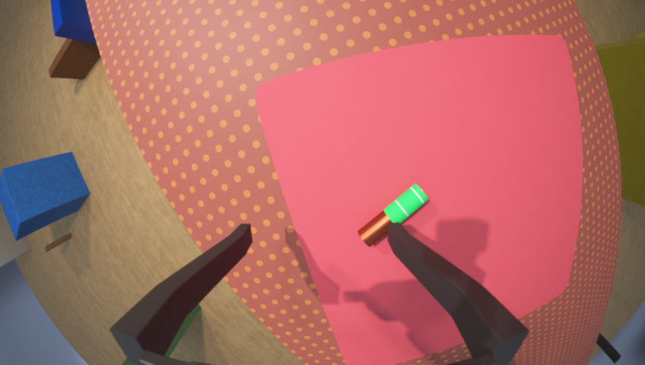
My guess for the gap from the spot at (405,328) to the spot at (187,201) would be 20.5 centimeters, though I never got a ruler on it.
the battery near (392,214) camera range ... 20.3 centimeters
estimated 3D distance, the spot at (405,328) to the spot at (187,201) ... 27.8 centimeters
